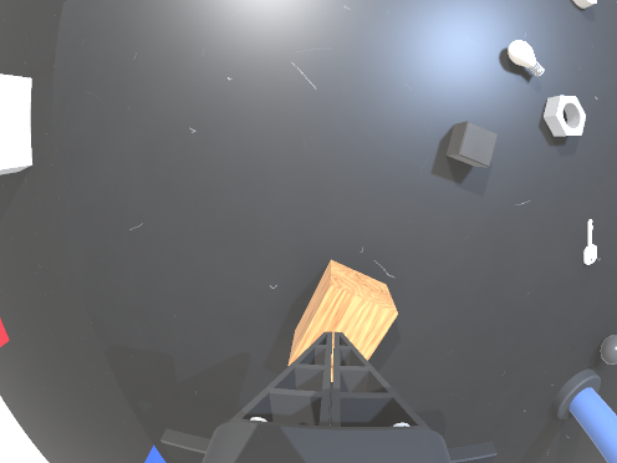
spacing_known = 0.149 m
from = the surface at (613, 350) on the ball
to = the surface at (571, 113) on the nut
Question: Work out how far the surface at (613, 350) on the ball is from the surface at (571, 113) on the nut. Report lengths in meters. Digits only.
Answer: 0.149

